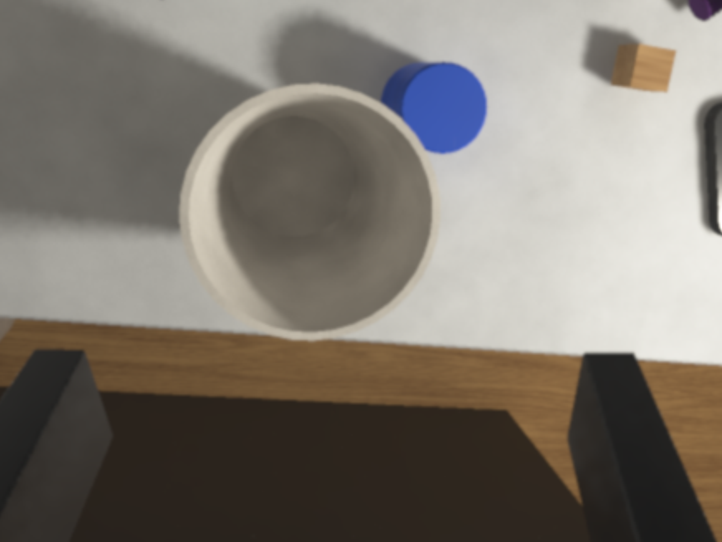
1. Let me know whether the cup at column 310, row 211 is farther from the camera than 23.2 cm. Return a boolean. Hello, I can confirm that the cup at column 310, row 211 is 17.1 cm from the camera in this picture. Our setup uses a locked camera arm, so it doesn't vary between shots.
False.
